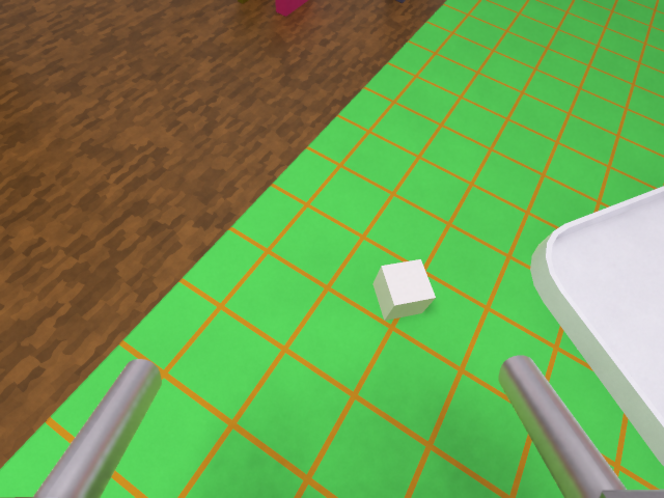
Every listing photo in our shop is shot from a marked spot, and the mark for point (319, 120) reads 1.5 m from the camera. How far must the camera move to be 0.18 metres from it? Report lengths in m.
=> 1.32 metres
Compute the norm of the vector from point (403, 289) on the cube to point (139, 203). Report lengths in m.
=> 1.187 metres
